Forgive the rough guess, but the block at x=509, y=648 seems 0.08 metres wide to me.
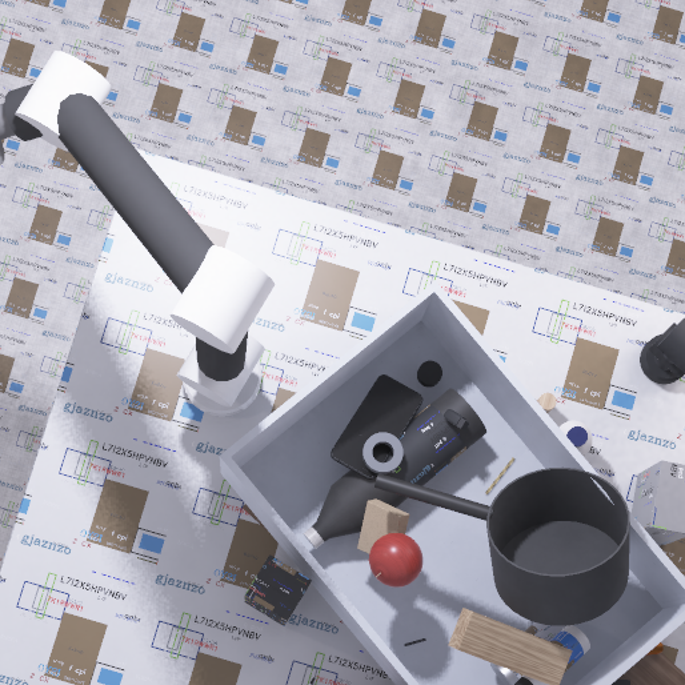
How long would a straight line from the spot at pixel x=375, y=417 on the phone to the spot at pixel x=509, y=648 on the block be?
0.41 metres

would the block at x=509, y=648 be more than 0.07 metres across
No

